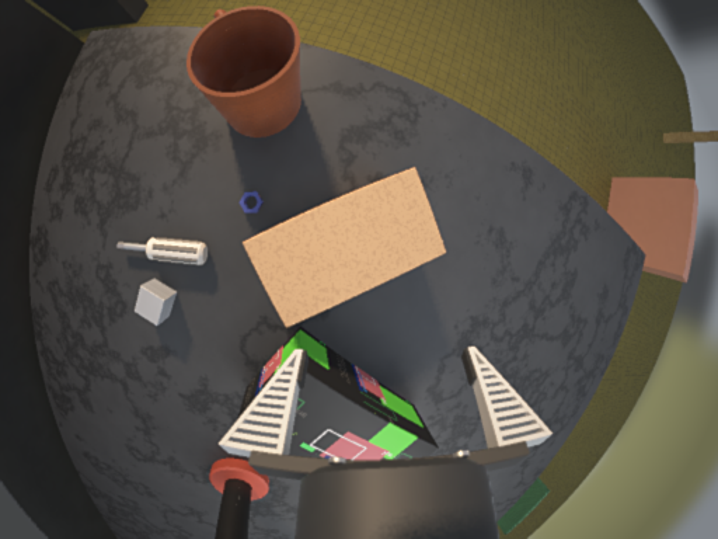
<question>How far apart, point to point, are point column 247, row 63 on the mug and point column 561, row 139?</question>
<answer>About 1592 millimetres.</answer>
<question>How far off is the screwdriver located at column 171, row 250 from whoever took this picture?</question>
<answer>About 224 millimetres.</answer>
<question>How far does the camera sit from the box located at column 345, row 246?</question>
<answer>About 201 millimetres.</answer>
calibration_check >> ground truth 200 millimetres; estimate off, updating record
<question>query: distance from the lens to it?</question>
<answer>200 millimetres.</answer>
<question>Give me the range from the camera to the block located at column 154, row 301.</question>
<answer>About 220 millimetres.</answer>
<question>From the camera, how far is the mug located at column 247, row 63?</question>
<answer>About 199 millimetres.</answer>
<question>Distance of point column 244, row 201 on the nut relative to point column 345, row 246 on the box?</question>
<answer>About 115 millimetres.</answer>
